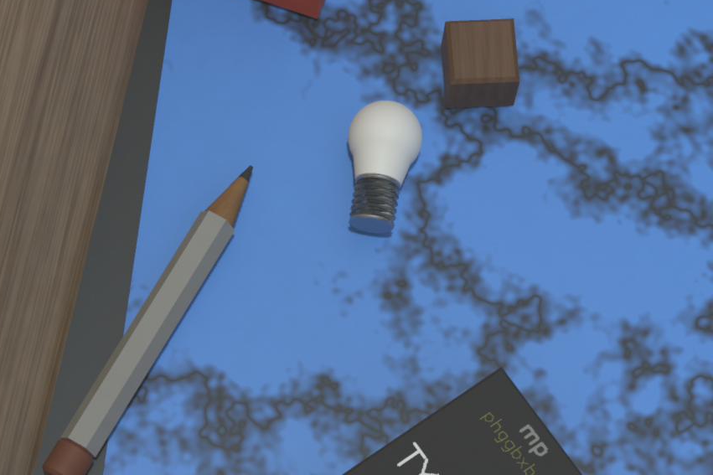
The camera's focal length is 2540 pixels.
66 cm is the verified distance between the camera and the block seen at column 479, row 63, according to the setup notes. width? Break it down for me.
Distance ~ 66.0 cm (given)
Opposite edges: (442, 64), (517, 61)
Size in pixels = sqrt((517 - 442)**2 + (64 - 61)**2) = 75 px
Physical size = distance * size in pixels / focal length = 66.0 * 75 / 2540 = 1.9 cm
